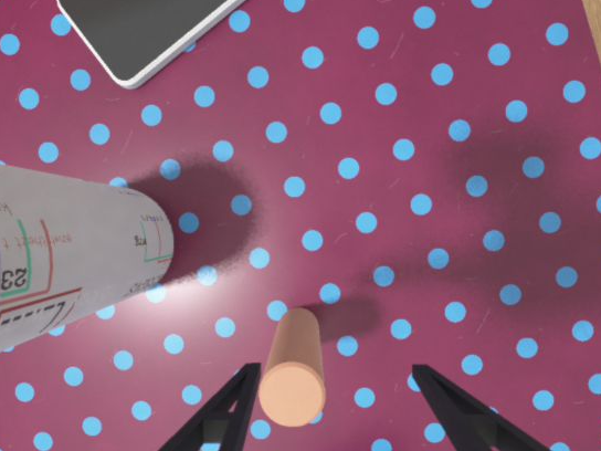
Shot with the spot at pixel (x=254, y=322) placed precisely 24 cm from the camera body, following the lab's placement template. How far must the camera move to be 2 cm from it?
22 cm.
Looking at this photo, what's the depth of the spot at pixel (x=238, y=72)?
Approx. 23.9 cm.
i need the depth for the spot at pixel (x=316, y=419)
Approx. 23.9 cm.
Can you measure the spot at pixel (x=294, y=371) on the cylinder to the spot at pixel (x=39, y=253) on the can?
Approx. 10.8 cm.
